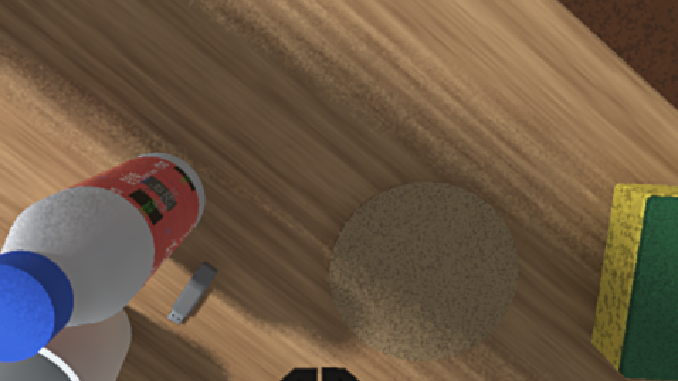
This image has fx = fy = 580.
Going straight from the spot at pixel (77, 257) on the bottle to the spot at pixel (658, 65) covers 112.9 centimetres.
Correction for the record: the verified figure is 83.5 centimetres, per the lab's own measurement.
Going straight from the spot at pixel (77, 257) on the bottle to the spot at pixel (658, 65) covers 83.5 centimetres.
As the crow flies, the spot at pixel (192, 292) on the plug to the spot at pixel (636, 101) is 19.2 centimetres.
